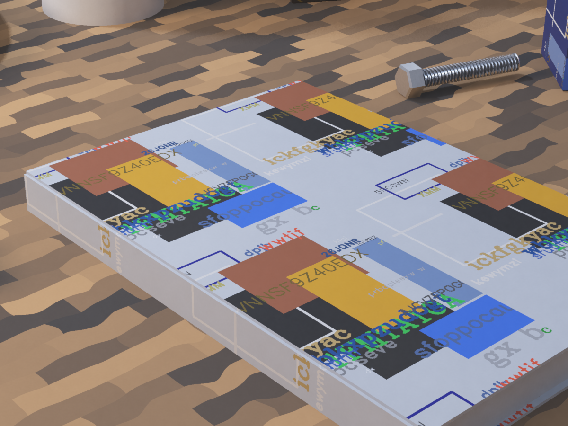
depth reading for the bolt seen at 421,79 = 49 centimetres
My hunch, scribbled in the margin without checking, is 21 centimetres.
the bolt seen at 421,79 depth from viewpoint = 49 centimetres
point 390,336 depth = 32 centimetres
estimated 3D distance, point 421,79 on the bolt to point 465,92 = 2 centimetres
